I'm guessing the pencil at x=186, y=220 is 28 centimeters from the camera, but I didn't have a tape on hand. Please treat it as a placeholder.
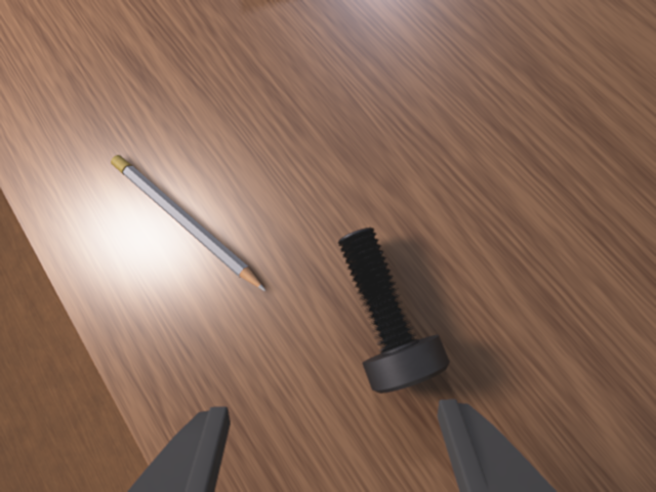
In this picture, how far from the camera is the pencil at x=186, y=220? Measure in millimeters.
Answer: 247 millimetres
